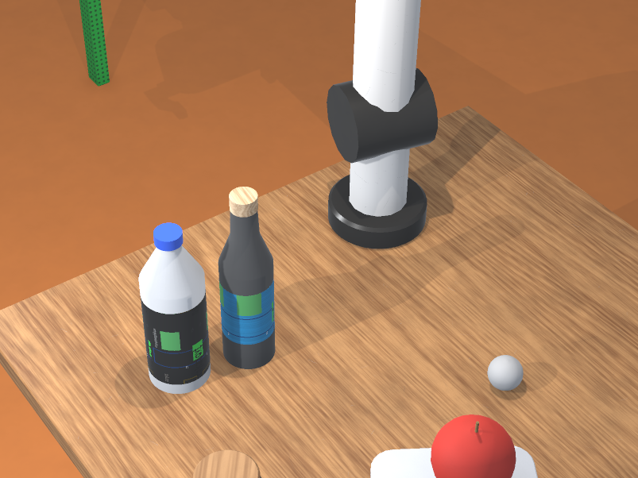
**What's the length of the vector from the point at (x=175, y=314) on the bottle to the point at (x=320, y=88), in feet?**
5.6

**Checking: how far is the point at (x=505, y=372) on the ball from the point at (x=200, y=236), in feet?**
1.5

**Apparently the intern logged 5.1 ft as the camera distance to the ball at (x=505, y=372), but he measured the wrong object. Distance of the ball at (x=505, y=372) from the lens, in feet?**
4.8

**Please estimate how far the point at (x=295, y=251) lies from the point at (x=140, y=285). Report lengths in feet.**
1

